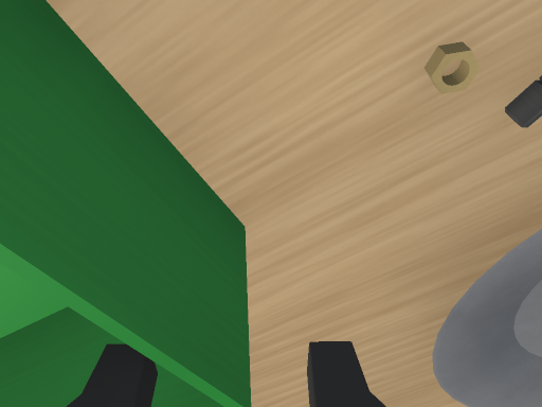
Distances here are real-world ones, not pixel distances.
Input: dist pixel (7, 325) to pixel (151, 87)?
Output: 14.3 centimetres
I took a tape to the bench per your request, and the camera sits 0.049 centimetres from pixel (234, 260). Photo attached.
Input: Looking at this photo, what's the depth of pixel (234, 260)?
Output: I think there's been a mix-up: it looks like 15.4 centimetres, not 0.049 centimetres.
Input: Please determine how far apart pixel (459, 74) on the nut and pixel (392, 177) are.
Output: 4.4 centimetres
